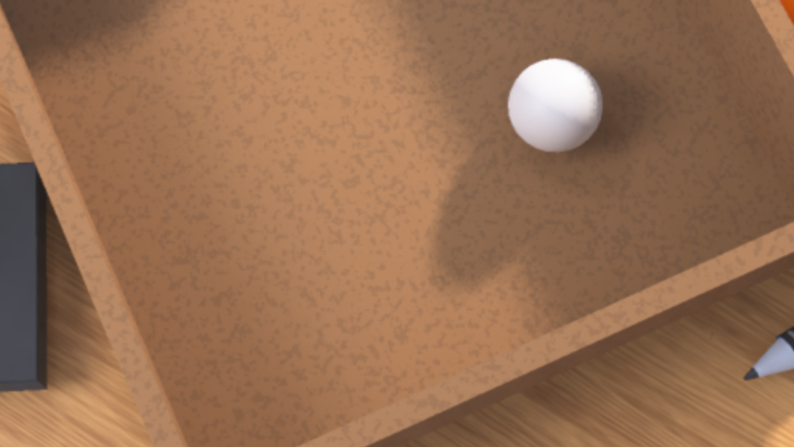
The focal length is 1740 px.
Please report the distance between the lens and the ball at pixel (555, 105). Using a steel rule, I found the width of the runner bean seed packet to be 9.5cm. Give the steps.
Actual span ≈ 3.9 cm
Endpoints: (508, 105), (601, 105)
Apparent span = 601 − 508 = 93 px
Distance = focal length × actual span ÷ apparent span = 1740 × 3.9 ÷ 93 = 73.0 cm
